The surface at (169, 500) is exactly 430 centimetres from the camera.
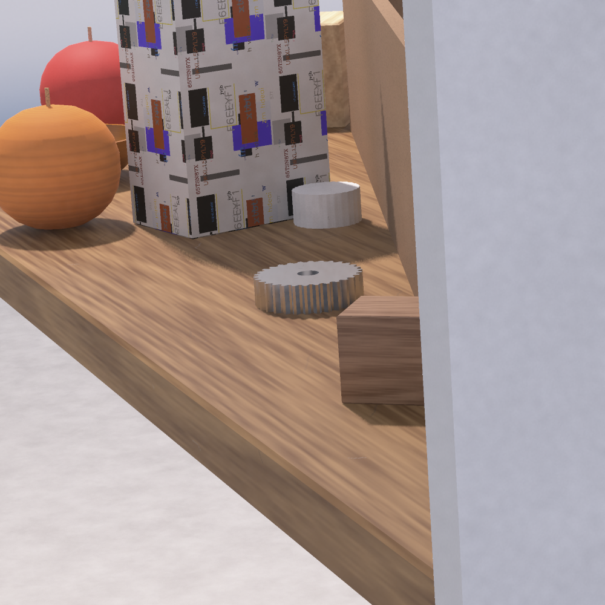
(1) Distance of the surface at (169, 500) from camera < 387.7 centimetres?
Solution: no
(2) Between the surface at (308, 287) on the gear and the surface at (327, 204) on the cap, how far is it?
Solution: roughly 23.4 centimetres
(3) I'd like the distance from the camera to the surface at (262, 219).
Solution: roughly 150.3 centimetres
